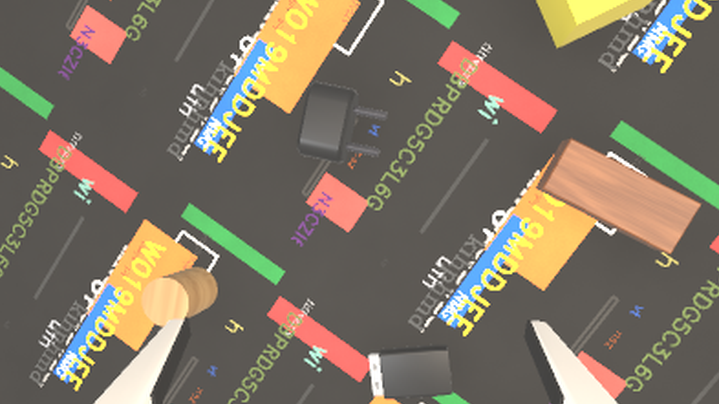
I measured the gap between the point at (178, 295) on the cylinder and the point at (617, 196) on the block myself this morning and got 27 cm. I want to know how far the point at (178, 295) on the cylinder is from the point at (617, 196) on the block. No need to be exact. I'll go with the given 27 cm.
